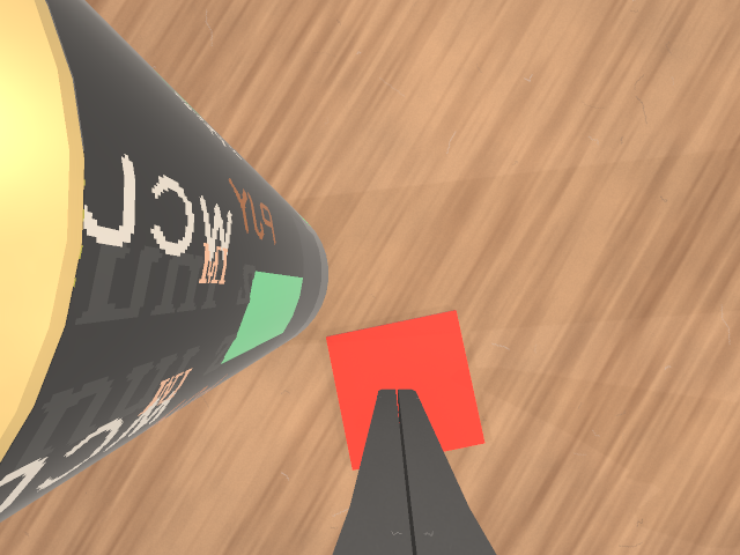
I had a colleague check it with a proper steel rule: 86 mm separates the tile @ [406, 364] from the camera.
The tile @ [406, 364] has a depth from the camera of 86 mm.
